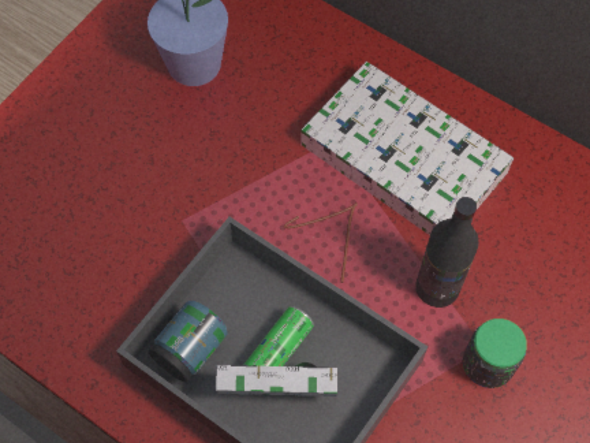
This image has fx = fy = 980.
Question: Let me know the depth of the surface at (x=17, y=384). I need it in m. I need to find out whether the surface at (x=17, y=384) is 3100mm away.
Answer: 2.35

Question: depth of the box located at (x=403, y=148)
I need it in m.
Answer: 1.75

